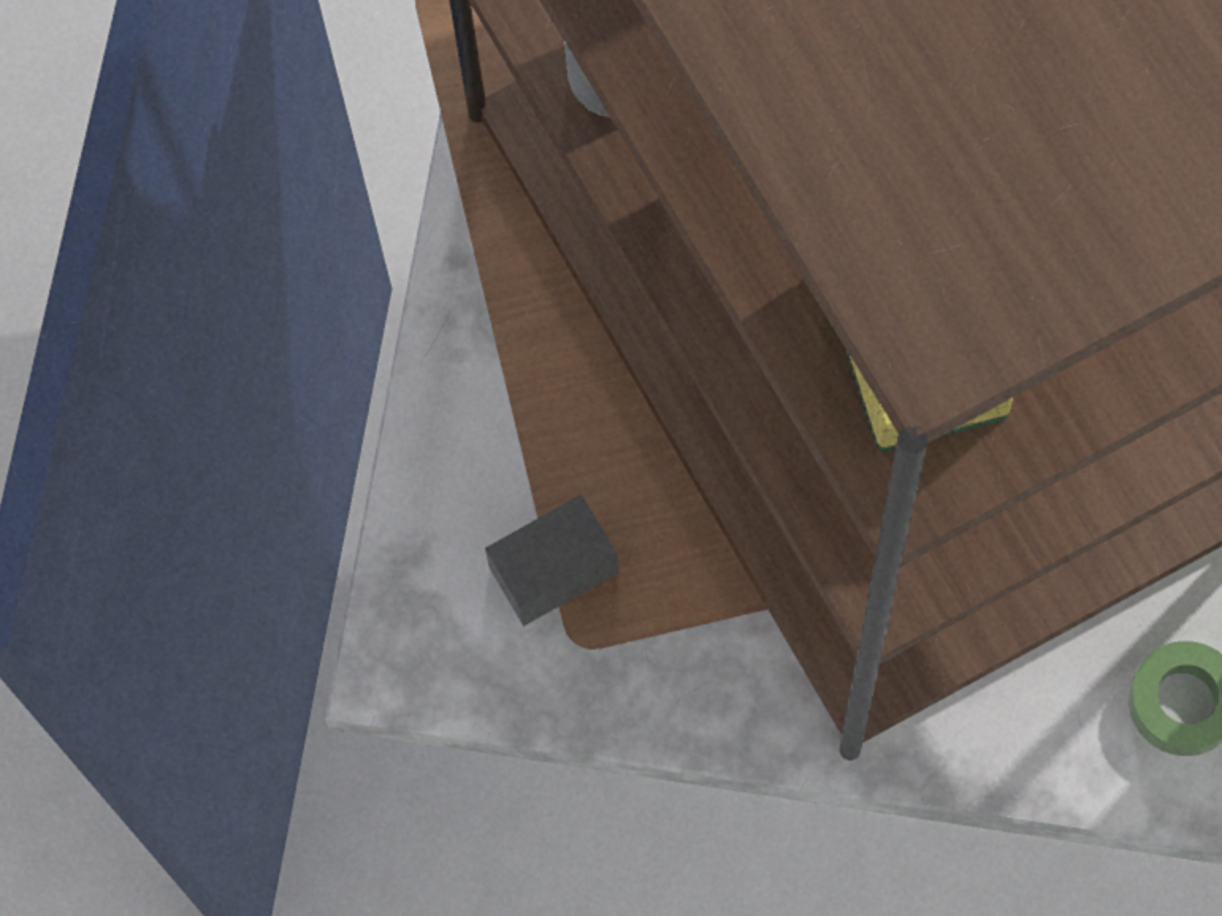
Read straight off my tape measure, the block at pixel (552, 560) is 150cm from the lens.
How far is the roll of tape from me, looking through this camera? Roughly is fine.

149cm

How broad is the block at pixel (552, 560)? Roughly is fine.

6cm

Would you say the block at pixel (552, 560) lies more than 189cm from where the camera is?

No

